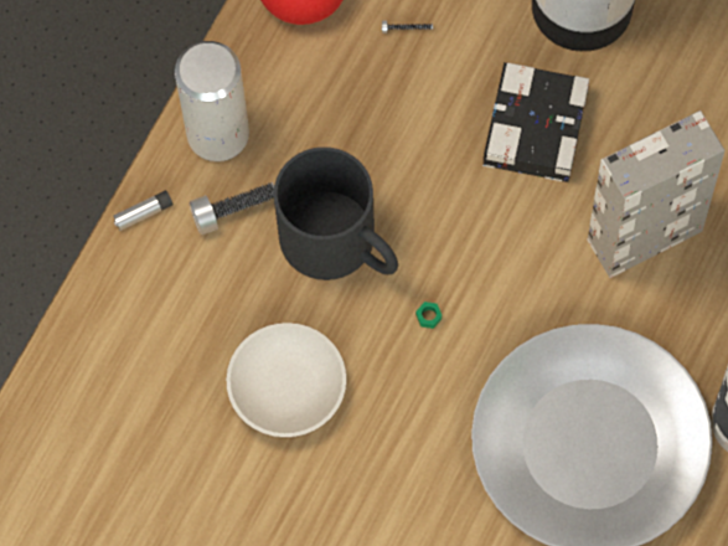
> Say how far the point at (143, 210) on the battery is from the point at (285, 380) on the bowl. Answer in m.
About 0.19 meters
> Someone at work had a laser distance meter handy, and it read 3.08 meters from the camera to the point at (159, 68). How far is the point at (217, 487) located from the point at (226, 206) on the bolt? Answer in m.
About 0.24 meters
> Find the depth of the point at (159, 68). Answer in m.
3.08 meters
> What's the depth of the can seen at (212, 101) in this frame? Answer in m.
About 2.2 meters
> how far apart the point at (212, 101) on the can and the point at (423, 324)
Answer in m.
About 0.26 meters
